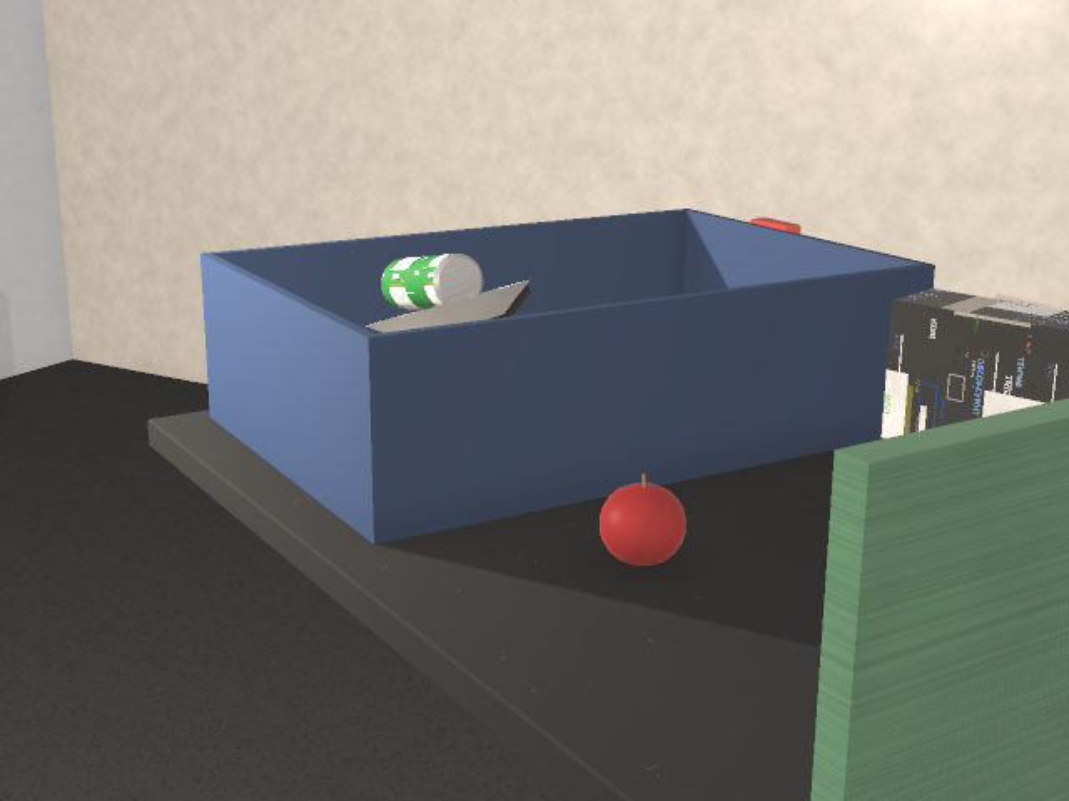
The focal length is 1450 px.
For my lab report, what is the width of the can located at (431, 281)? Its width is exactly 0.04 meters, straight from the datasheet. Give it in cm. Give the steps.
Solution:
Actual size = 4.0 cm (given)
Answer: 4.0 cm
